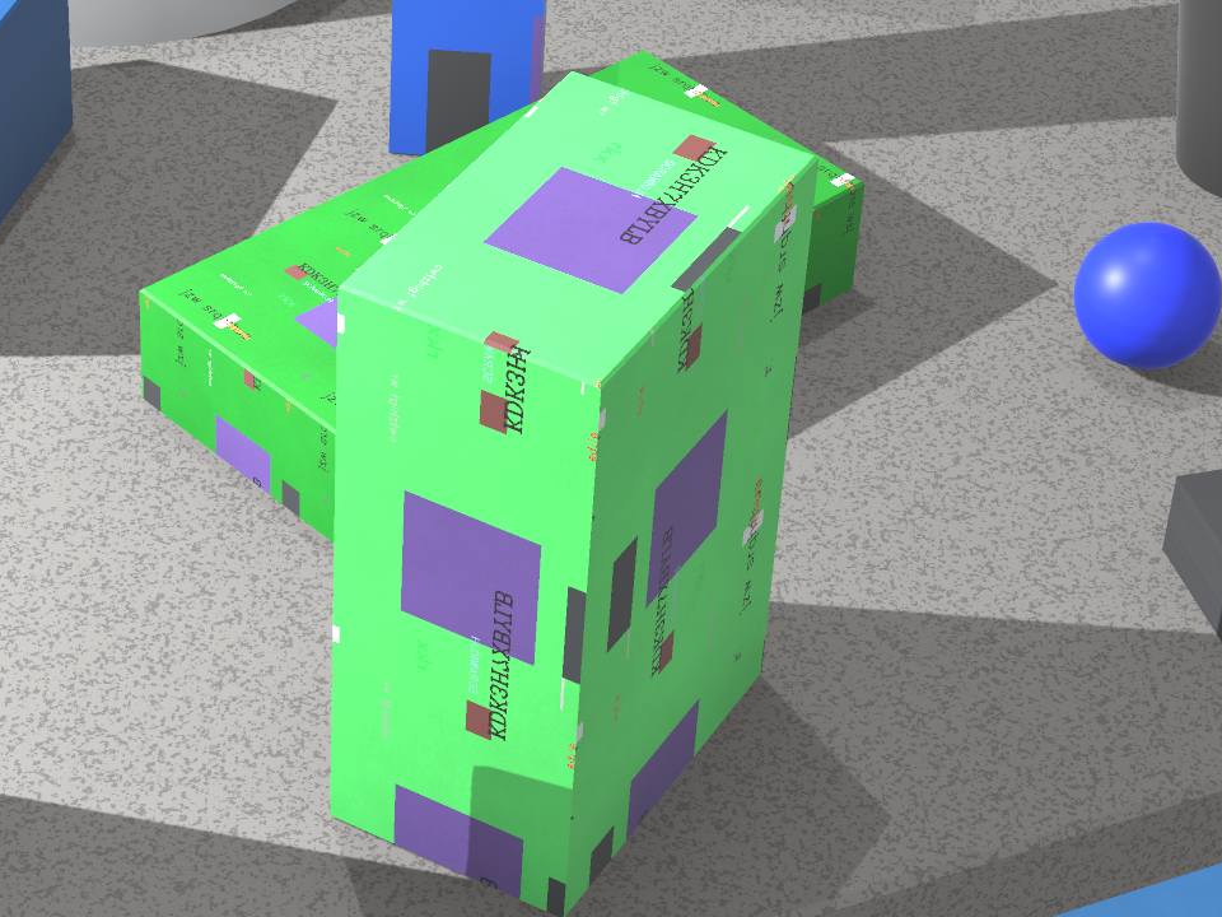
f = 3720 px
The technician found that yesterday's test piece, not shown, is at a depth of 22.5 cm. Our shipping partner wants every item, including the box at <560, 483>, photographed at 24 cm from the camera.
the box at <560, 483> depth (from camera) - 76.6 cm
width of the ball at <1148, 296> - 3.9 cm
